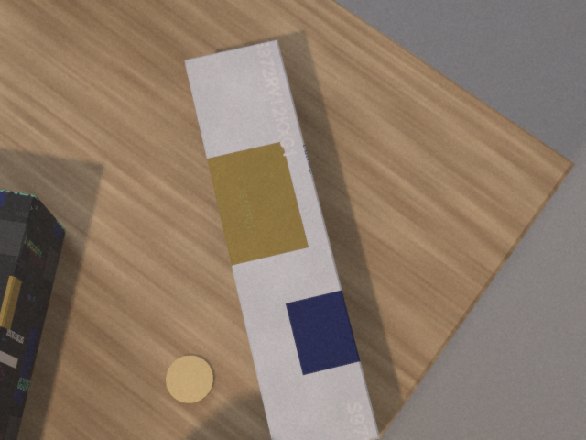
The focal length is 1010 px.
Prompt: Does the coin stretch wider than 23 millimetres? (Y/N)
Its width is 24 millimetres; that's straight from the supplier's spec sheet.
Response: Y.

